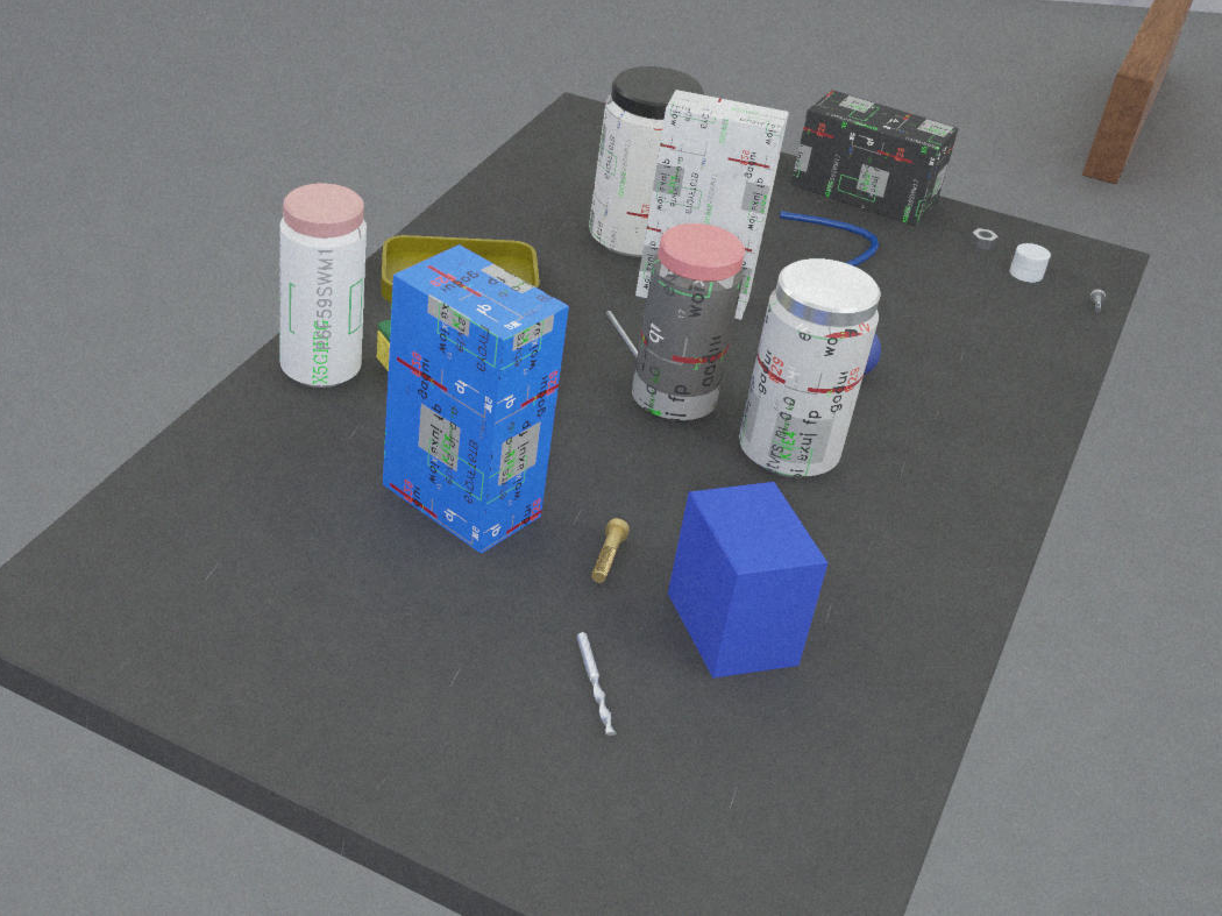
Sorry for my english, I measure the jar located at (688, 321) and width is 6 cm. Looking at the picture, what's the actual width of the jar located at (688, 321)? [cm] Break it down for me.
True size = 6.0 cm (given)
Answer: 6.0 cm
